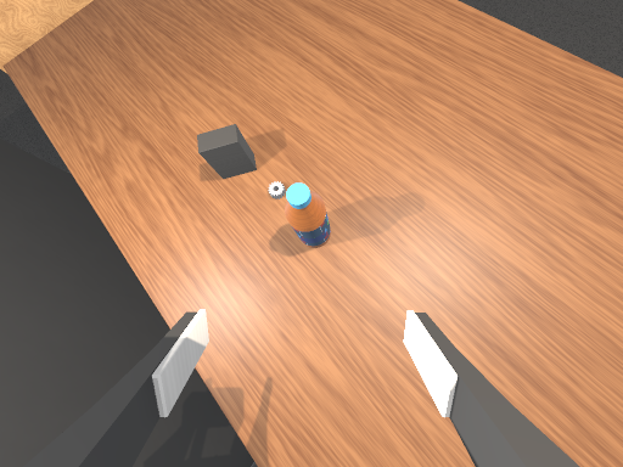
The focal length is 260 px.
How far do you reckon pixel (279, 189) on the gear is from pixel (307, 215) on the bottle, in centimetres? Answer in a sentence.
Going straight from pixel (279, 189) on the gear to pixel (307, 215) on the bottle covers 17 cm.
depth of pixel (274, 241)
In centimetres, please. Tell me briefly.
Measured from the camera, pixel (274, 241) is 48.3 cm away.
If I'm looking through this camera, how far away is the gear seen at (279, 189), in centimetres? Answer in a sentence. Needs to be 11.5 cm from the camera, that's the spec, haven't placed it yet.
The z-distance from the camera to the gear seen at (279, 189) is 49.6 cm.
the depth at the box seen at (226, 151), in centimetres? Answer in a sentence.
The box seen at (226, 151) is at a depth of 46.3 cm.
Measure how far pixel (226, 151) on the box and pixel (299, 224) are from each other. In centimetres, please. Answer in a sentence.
As the crow flies, pixel (226, 151) on the box to pixel (299, 224) is 21.4 cm.
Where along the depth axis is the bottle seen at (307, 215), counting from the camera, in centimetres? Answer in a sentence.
Along the camera's viewing axis, the bottle seen at (307, 215) is 34.7 cm out.
